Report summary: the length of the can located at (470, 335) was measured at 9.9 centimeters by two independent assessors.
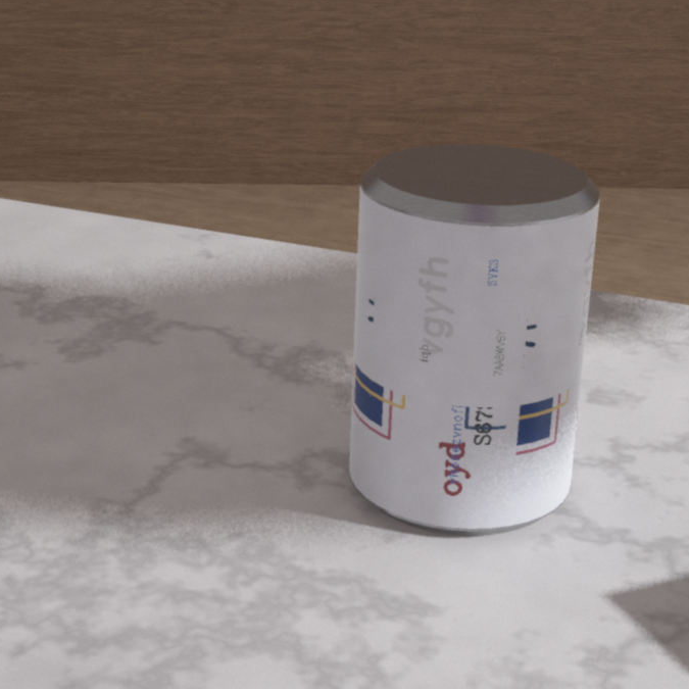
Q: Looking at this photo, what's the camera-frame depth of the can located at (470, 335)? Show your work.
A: True size = 9.9 cm (as stated)
Opposite edges: (449, 533), (484, 144)
Size in the image = √((484 − 449)² + (533 − 144)²) = 391 px
Focal length ≈ 1460 px
Depth = focal length × true size / size in the image = 1460 × 9.9 / 391 = 37.0 cm
